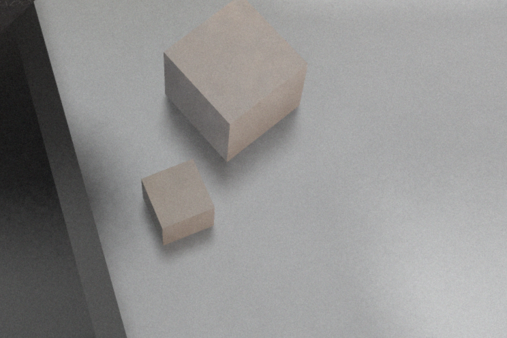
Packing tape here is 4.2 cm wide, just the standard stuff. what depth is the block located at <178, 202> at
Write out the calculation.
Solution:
Physical size ≈ 2.8 cm
Opposite edges: (149, 213), (206, 190)
Size in the image = √((206 − 149)² + (213 − 190)²) = 61 px
Focal length ≈ 1260 px
Distance = focal length × physical size / size in the image = 1260 × 2.8 / 61 = 57.8 cm
